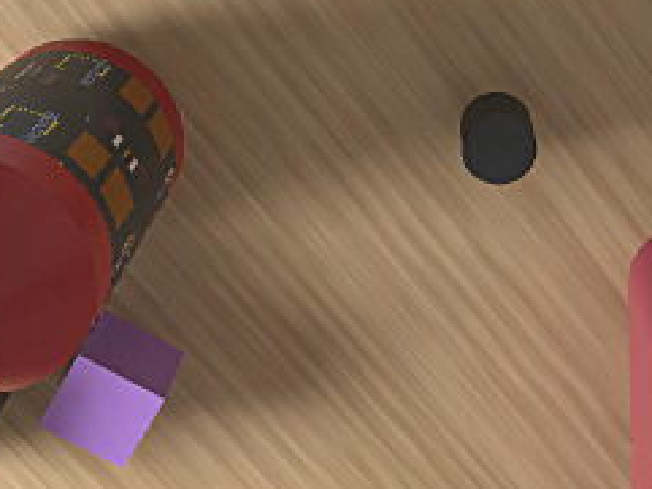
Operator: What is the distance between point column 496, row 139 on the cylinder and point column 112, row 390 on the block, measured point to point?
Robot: 15.4 centimetres
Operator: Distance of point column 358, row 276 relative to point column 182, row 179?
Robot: 6.9 centimetres
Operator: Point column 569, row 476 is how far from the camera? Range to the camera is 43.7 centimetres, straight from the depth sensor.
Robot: 43.7 centimetres
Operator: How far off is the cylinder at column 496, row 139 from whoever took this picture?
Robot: 35.8 centimetres
